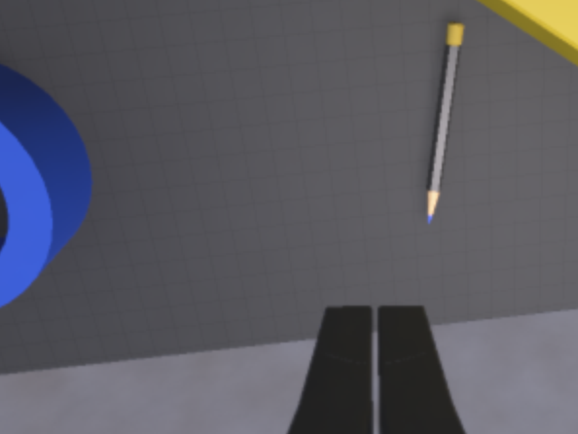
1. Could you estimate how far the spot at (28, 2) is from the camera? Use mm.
295 mm.
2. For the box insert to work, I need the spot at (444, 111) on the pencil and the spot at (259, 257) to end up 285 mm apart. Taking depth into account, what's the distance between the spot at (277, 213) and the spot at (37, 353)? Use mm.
158 mm.
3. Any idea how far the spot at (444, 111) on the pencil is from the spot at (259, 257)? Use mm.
125 mm.
